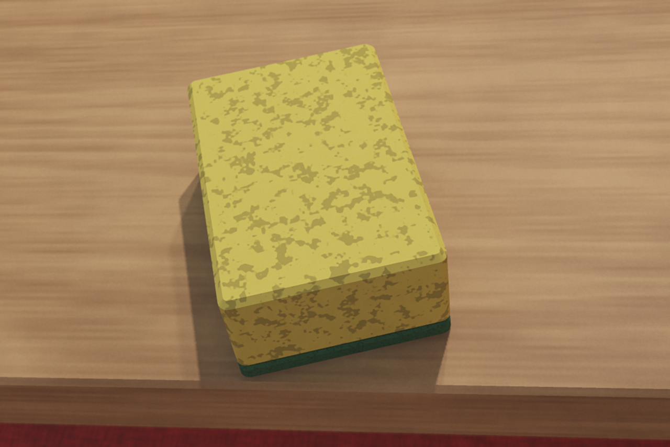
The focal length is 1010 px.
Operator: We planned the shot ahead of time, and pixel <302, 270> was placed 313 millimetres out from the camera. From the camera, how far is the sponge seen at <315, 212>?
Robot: 329 millimetres.
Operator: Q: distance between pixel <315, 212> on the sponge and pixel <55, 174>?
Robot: 140 millimetres.
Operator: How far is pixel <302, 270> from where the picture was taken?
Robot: 313 millimetres.
